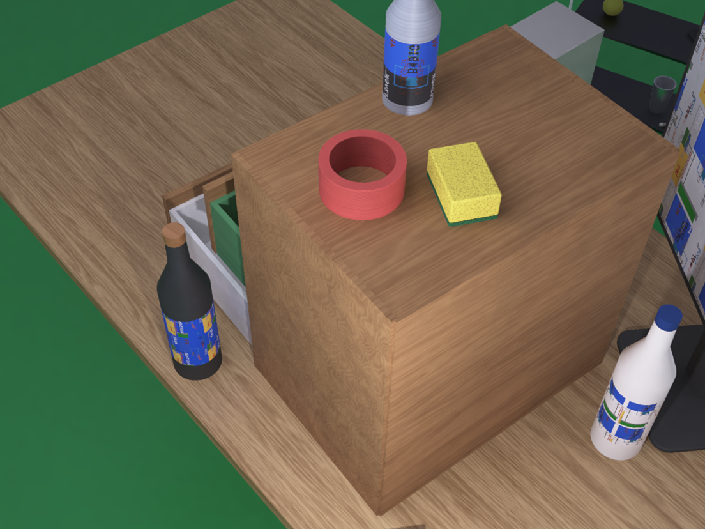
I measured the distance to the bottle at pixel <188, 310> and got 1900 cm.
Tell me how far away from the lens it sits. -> Roughly 135.1 cm. The 1900 cm figure must have the wrong number or unit.
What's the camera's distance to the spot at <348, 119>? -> Close to 120.7 cm.
